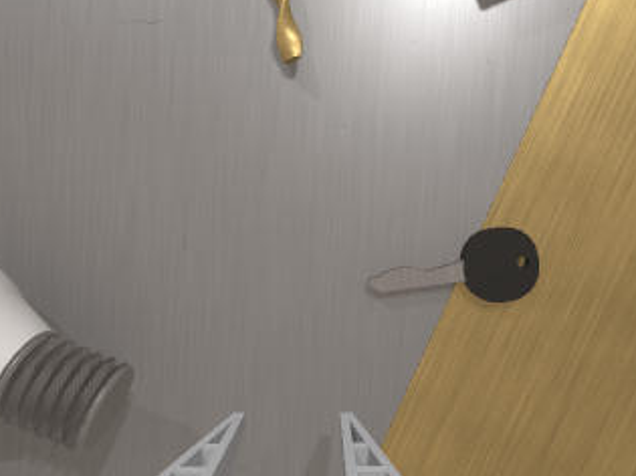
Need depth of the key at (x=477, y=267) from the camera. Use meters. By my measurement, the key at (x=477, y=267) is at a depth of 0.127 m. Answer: 0.127
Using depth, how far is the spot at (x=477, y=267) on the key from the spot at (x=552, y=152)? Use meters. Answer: 0.04
